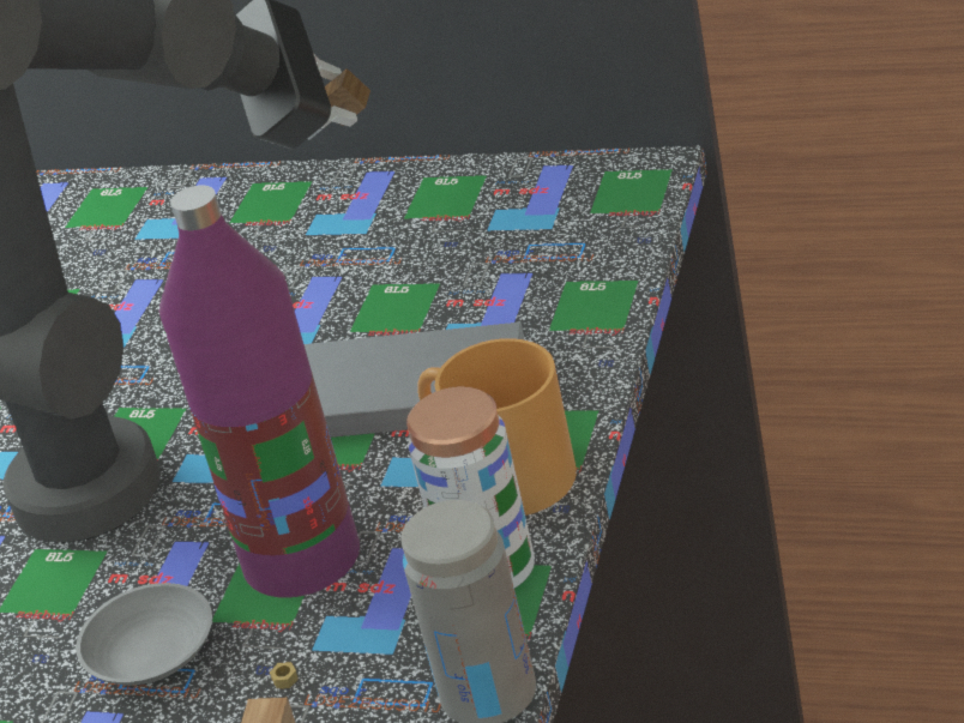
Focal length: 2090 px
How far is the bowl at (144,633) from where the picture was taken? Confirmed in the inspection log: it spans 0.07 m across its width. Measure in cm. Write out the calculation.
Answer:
Physical span = 7.0 cm (your figure)
Endpoints: (80, 660), (210, 608)
Span in pixels = sqrt((210 - 80)^2 + (660 - 608)^2) = 140 px
Depth = focal length * physical span / span in pixels = 2090 * 7.0 / 140 = 104.5 cm
